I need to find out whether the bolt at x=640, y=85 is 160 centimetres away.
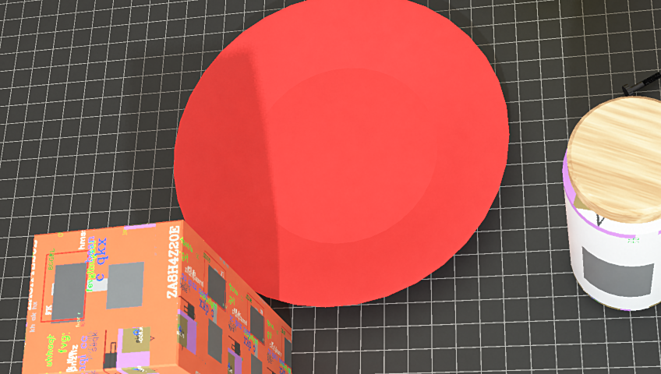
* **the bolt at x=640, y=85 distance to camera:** 65.9 centimetres.
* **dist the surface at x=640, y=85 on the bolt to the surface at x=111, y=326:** 35.4 centimetres.
